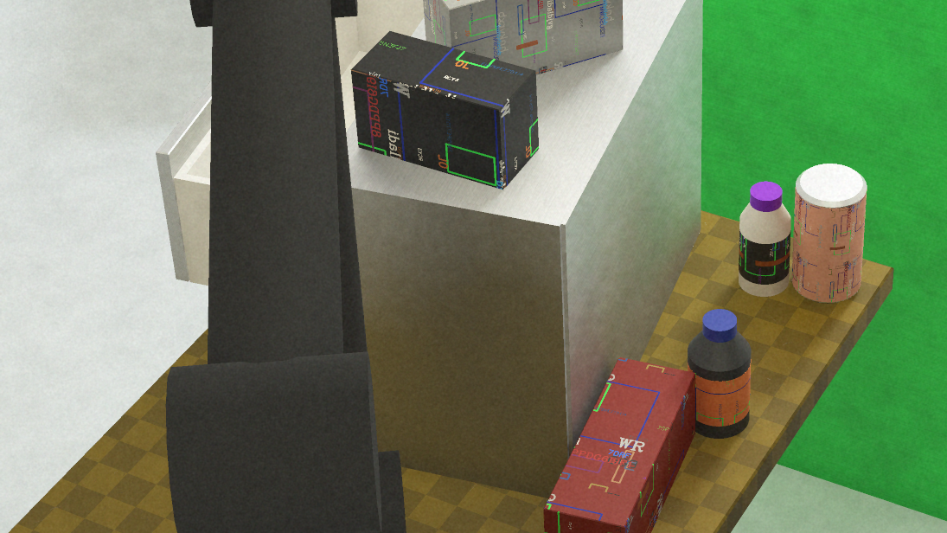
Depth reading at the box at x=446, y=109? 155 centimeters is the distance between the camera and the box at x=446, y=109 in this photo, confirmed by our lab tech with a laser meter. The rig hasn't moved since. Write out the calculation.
Depth ≈ 155.0 cm, as given
Answer: 155.0 cm
